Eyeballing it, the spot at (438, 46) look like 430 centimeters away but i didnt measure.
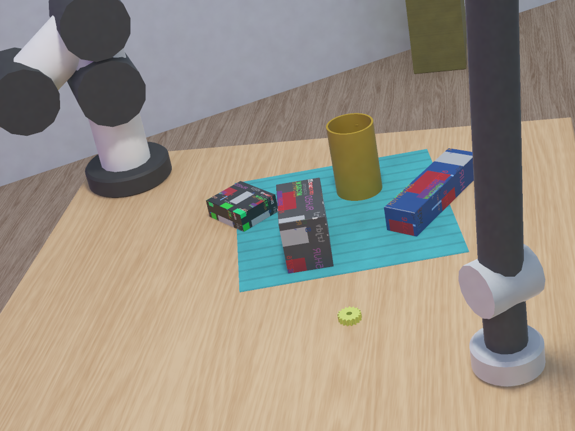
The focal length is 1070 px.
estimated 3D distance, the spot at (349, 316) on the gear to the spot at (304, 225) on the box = 15.4 centimeters.
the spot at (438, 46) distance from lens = 405.7 centimeters.
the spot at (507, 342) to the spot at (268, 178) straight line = 64.5 centimeters.
